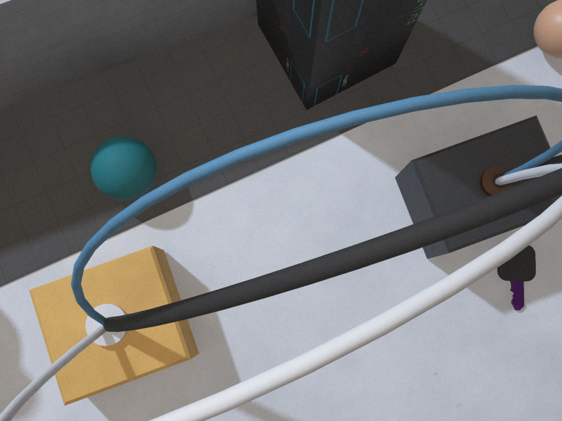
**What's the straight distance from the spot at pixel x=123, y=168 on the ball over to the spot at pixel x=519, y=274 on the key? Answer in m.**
0.273 meters

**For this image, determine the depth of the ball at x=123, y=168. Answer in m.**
0.396 meters

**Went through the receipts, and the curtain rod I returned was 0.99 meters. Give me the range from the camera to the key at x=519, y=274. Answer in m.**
0.427 meters

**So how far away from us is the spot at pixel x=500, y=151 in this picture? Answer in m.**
0.381 meters

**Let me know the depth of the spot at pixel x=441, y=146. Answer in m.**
0.442 meters

